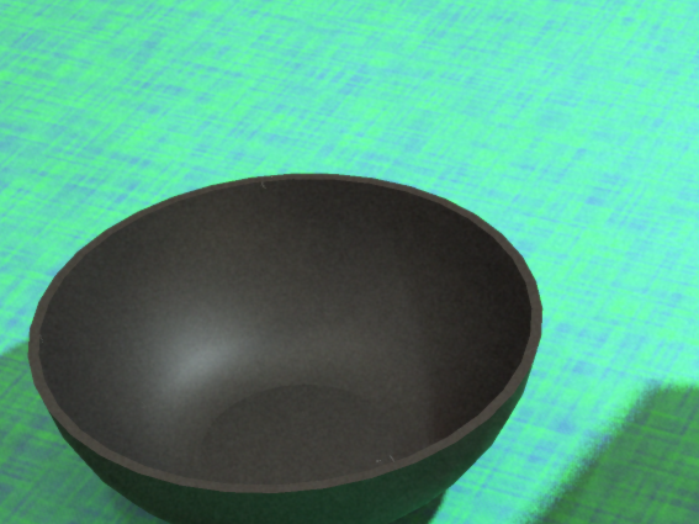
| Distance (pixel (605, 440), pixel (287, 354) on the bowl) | 9.9 cm |
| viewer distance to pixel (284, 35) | 81.3 cm |
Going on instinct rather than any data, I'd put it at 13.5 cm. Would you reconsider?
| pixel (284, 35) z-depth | 81.3 cm |
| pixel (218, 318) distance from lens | 65 cm |
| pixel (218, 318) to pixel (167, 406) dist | 3.4 cm |
